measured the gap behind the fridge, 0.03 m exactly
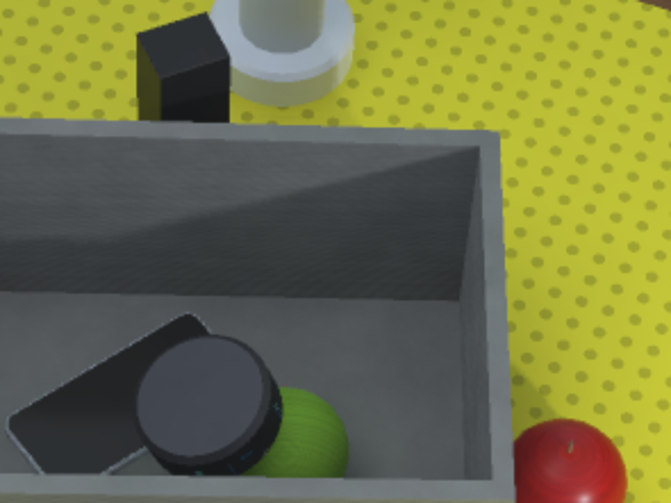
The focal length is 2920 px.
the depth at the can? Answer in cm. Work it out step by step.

True size ~ 8.4 cm
Edges: (156, 459), (258, 358)
Size in pixels = sqrt((258 - 156)**2 + (459 - 358)**2) = 144 px
Depth = focal length * true size / size in pixels = 2920 * 8.4 / 144 = 170.3 cm
